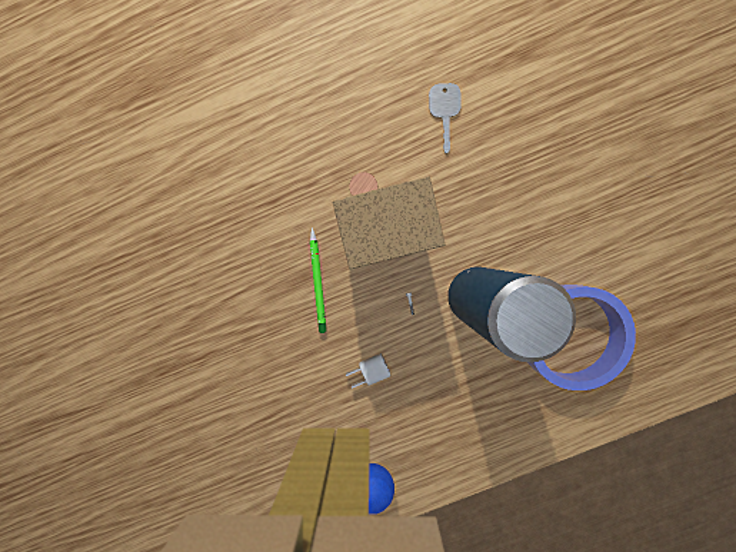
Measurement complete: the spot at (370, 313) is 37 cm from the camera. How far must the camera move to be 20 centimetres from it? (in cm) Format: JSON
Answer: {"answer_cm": 17}
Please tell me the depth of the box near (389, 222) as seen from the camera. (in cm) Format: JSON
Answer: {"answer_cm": 27.1}
